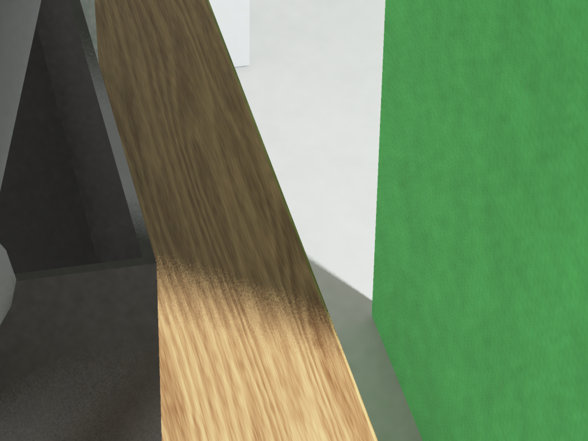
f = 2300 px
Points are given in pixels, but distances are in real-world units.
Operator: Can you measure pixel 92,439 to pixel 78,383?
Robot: Going straight from pixel 92,439 to pixel 78,383 covers 3.3 cm.
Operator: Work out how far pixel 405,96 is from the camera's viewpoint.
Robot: The camera is separated from pixel 405,96 by 216 cm.
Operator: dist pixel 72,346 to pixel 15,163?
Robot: The vector from pixel 72,346 to pixel 15,163 has a length of 25.8 cm.
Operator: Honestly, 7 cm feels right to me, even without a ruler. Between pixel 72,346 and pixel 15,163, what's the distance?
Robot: Taking depth into account, pixel 72,346 and pixel 15,163 are 25.8 cm apart.
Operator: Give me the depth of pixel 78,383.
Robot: Measured from the camera, pixel 78,383 is 98.7 cm away.
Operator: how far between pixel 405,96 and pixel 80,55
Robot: The Euclidean distance from pixel 405,96 to pixel 80,55 measures 107.7 cm.
